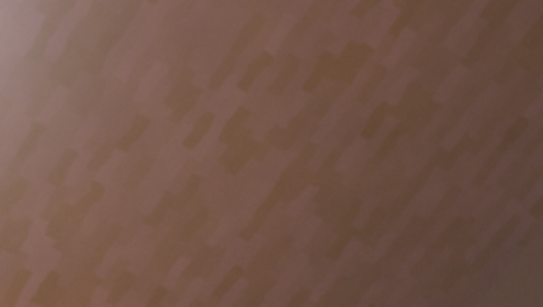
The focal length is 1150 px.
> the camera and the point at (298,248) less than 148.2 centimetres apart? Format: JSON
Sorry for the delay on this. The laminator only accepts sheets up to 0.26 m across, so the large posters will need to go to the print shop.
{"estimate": true}
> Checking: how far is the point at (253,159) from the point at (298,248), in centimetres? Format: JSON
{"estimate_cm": 10.6}
